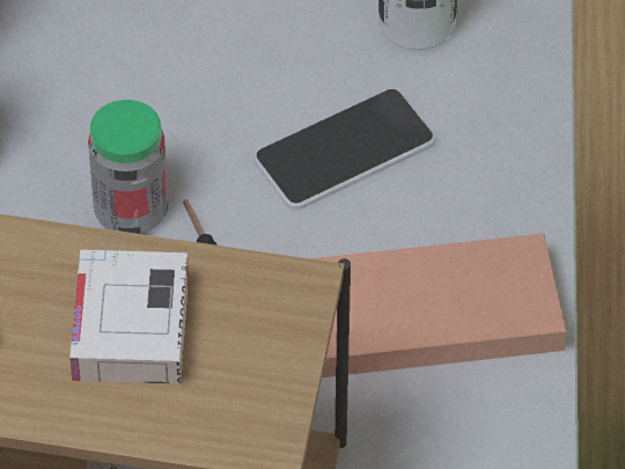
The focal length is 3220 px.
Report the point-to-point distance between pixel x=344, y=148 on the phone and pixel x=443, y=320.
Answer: 0.2 m.
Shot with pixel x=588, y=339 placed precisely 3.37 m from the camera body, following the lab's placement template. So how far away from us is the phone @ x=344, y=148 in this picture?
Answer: 2.64 m.
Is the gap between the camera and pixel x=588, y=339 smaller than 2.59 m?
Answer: Nope.
